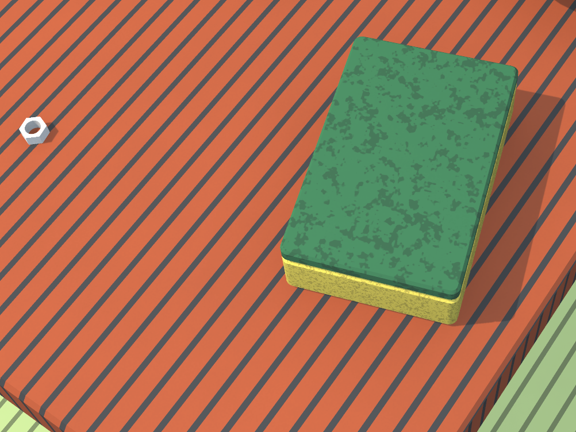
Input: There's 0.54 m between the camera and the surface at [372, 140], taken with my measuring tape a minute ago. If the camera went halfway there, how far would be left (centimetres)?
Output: 27
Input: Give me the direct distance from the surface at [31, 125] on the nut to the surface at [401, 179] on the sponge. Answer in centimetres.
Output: 20.4
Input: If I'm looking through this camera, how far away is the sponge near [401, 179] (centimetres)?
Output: 52.8
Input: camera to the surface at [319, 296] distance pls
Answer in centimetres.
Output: 54.2
